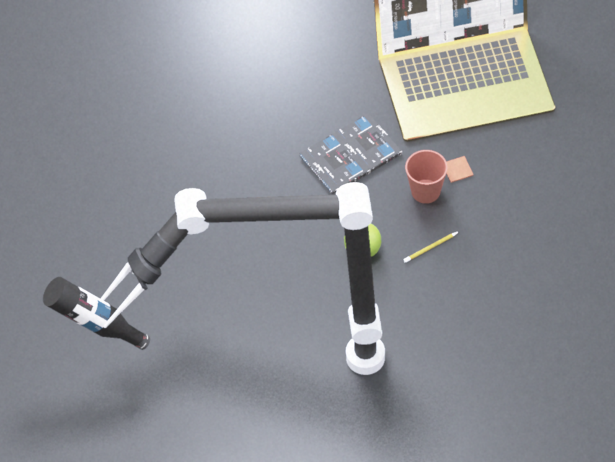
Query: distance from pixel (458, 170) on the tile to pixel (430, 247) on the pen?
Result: 0.2 meters
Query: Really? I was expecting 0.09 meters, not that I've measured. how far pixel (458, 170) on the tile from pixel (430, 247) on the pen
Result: 0.2 meters
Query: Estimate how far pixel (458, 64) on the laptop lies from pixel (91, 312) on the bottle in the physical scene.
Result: 1.11 meters
